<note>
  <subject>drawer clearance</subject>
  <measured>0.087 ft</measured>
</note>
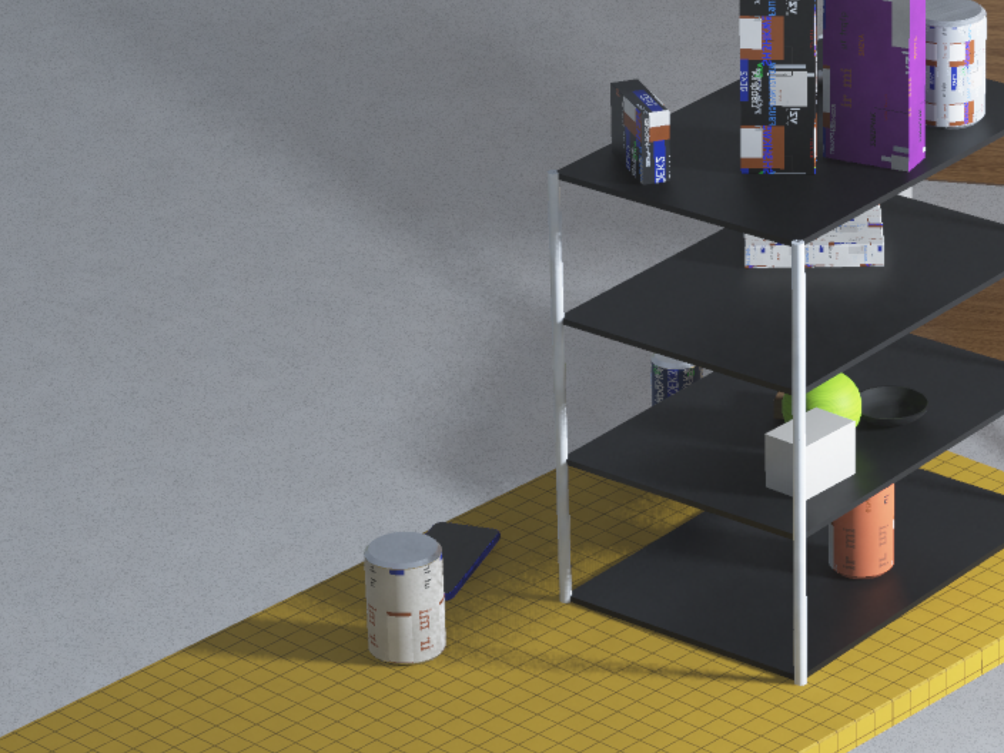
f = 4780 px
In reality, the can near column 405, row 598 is 0.2 ft wide.
